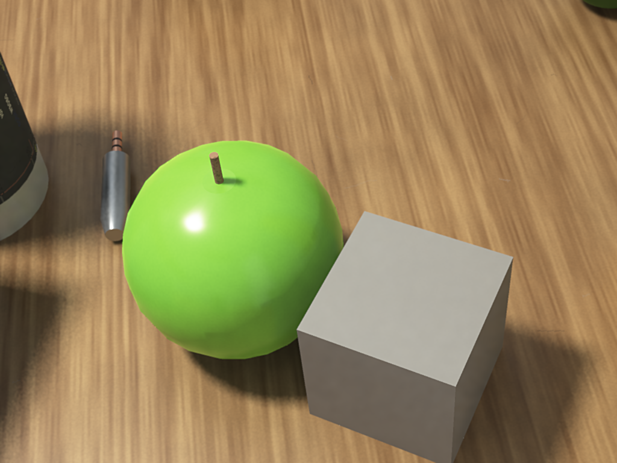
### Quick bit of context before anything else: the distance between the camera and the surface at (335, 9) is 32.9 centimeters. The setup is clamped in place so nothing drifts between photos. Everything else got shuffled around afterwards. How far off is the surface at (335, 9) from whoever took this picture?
32.9 centimeters

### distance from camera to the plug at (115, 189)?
27.6 centimeters

